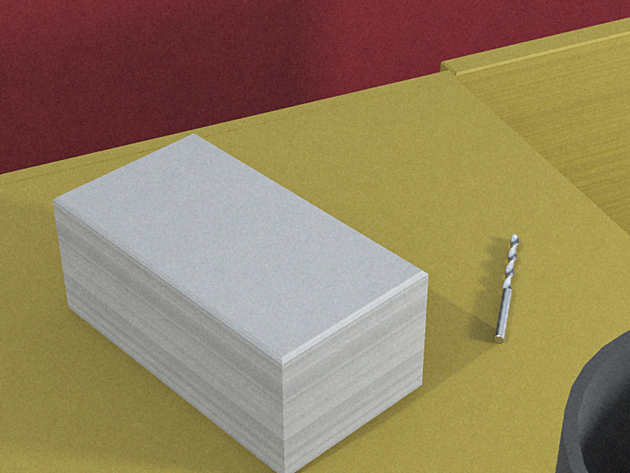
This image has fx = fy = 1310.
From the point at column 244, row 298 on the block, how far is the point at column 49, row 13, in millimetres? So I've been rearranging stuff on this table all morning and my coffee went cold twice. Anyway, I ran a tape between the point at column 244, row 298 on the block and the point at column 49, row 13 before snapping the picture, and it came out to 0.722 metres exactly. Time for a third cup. 722mm
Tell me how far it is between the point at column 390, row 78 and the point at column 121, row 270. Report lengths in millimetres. about 872mm
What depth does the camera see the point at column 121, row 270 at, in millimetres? about 451mm
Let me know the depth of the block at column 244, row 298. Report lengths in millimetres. about 421mm
